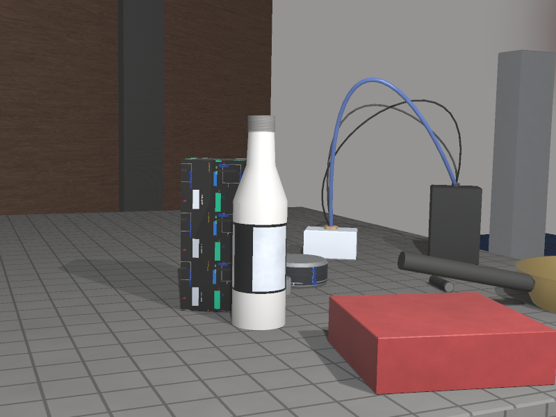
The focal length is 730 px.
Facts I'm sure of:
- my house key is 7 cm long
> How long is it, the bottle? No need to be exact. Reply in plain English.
It comes to about 23 cm.
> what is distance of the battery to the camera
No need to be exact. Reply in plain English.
Roughly 100 cm.
